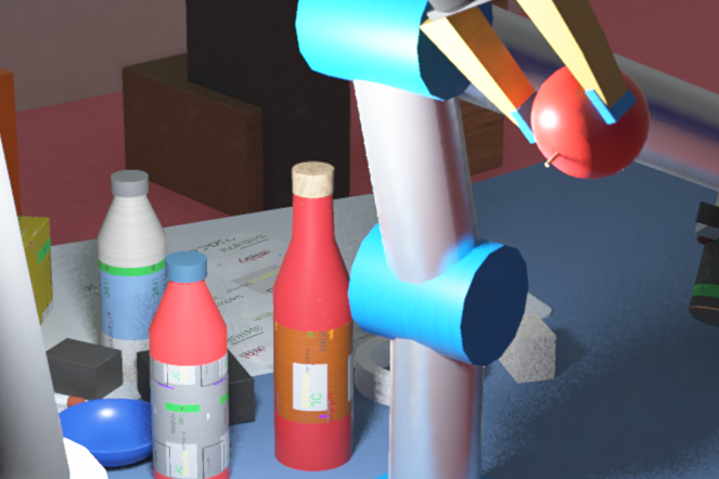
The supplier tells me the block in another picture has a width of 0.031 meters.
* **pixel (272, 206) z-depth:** 4.5 meters
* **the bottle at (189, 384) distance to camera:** 1.5 meters
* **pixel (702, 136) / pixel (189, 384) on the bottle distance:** 0.4 meters
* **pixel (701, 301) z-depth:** 1.7 meters
